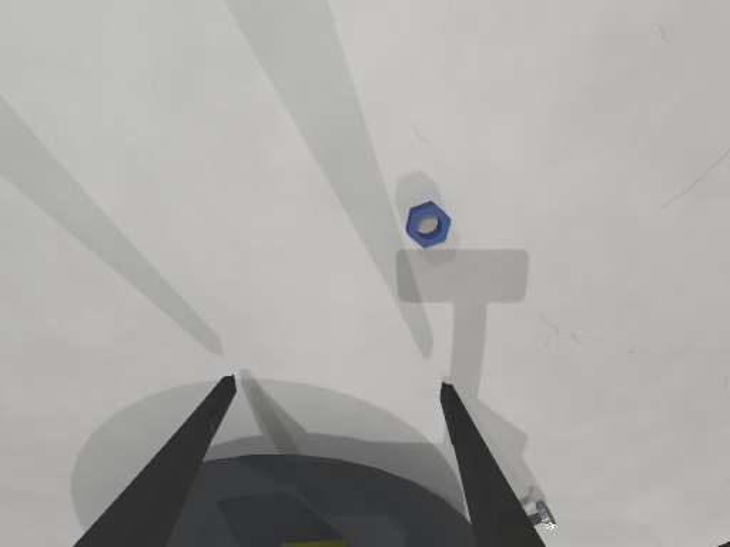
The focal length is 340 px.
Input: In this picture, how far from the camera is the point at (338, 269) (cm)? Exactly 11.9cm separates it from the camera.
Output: 11.9 centimetres.
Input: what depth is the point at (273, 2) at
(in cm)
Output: 8.8 centimetres.
